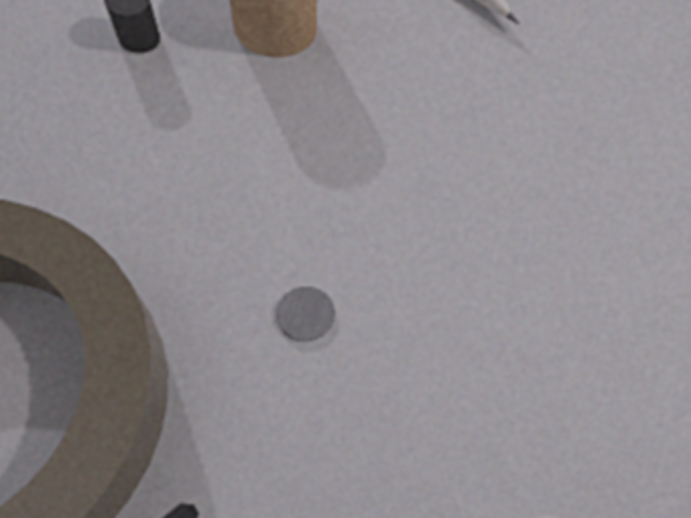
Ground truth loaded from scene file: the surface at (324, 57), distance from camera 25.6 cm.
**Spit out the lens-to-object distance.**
25.6 cm

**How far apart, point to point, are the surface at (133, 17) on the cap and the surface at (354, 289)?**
Approximately 12.2 cm

